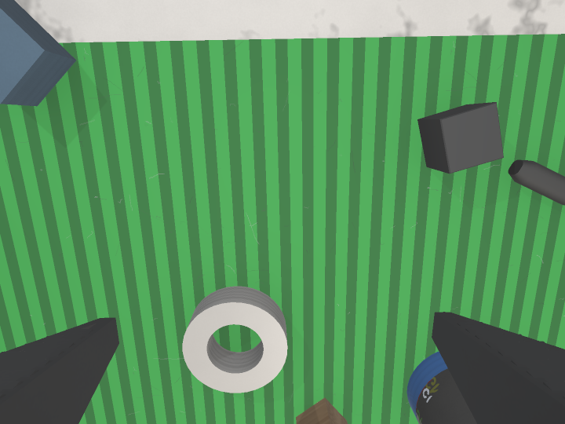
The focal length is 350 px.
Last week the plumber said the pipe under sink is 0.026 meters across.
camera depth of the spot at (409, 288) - 0.21 meters
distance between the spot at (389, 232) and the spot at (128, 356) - 0.177 meters
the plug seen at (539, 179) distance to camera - 0.181 meters
